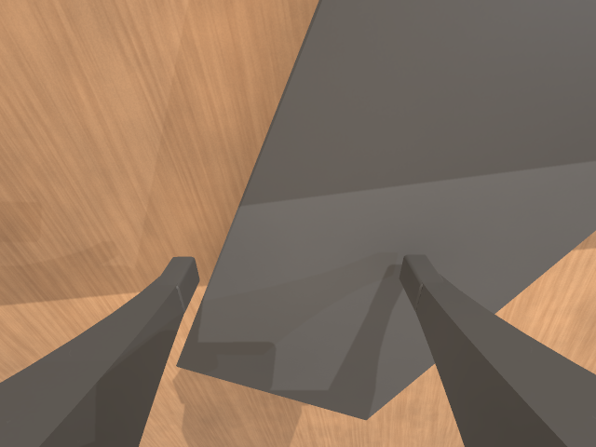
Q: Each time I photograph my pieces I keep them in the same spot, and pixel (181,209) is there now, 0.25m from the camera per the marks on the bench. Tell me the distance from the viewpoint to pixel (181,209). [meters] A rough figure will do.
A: 0.25m
